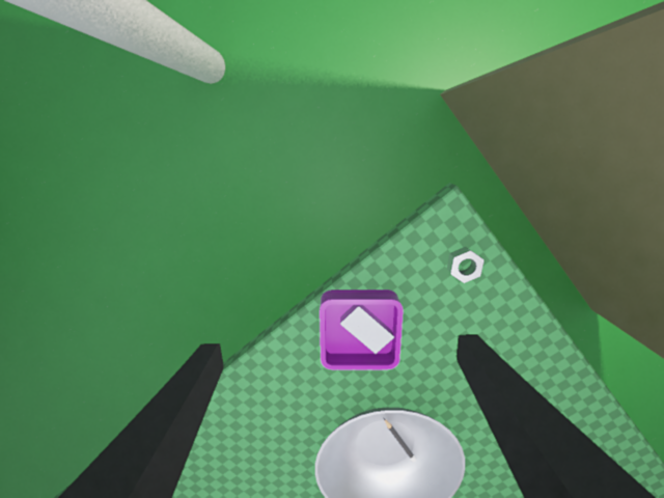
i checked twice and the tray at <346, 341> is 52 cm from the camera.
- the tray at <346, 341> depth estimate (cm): 52
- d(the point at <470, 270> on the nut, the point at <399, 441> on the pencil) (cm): 31
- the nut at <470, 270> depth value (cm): 48
